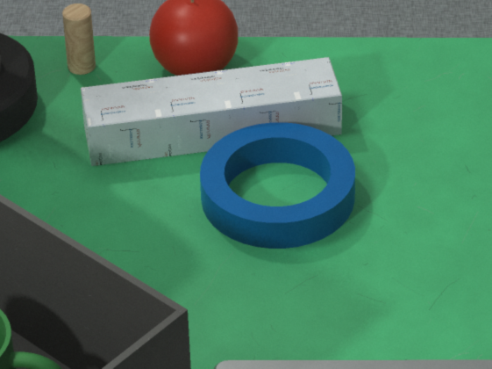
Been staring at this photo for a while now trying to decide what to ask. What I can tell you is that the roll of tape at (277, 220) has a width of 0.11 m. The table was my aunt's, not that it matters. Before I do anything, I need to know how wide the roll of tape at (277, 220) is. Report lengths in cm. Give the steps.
Physical size ≈ 11.0 cm (given)
There's nothing to calculate: the width is 11.0 cm.
